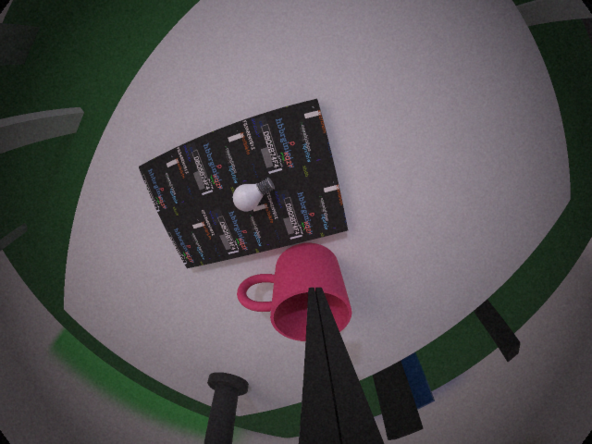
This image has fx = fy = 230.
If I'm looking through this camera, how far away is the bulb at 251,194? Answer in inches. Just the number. 7.4
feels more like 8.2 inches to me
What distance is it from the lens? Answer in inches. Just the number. 7.4
